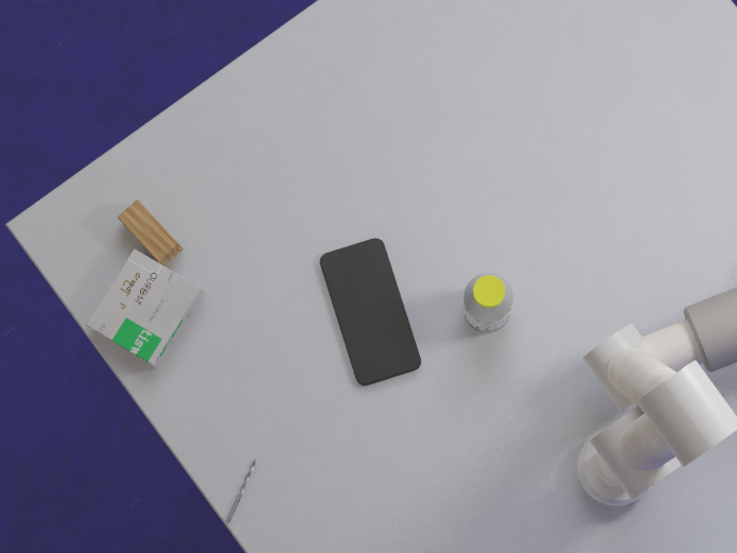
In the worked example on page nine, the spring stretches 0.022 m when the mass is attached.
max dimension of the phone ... 0.14 m
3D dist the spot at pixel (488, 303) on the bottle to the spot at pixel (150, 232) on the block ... 0.36 m
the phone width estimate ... 0.07 m
